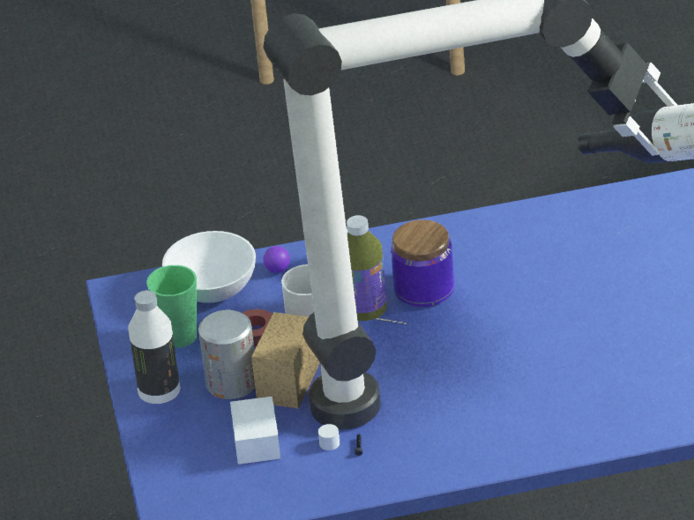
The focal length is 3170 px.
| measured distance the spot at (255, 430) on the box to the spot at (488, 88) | 2 metres |
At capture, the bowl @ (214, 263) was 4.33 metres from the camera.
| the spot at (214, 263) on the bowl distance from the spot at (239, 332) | 0.28 metres |
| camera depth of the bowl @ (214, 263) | 4.33 metres |
